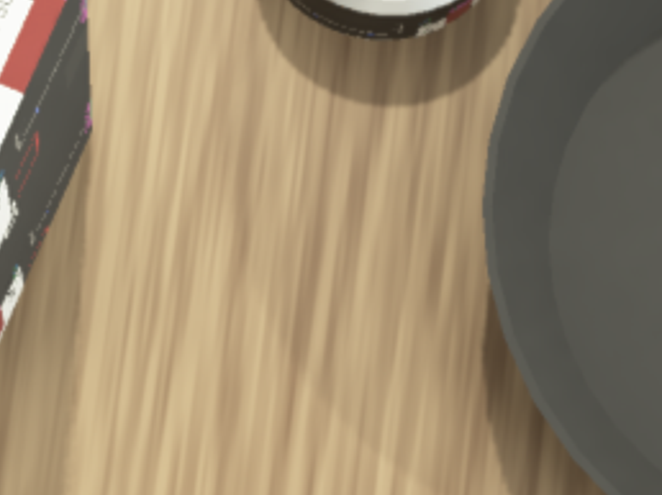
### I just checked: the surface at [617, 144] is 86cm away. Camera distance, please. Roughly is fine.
86cm.

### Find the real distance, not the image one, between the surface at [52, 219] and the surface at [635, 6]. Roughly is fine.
Around 20cm.

